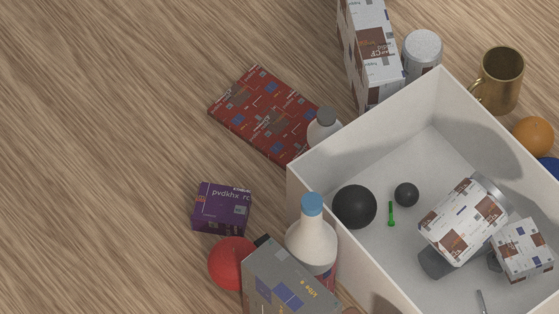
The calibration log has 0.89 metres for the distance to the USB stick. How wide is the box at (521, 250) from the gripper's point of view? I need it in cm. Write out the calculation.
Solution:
Distance ~ 221.2 cm
Edge pixels: (499, 262), (543, 239)
Apparent size = sqrt((543 - 499)**2 + (262 - 239)**2) = 50 px
Focal length ~ 1480 px
Physical size = distance * apparent size / focal length = 221.2 * 50 / 1480 = 7.5 cm
